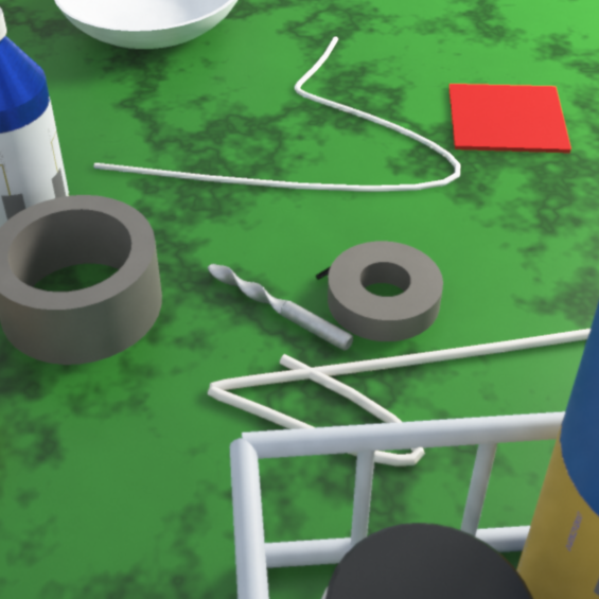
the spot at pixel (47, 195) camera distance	65 cm.
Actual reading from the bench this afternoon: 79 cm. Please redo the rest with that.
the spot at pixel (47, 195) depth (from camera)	79 cm.
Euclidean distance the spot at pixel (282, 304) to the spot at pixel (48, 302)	17.8 cm.
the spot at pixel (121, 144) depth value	91.4 cm.
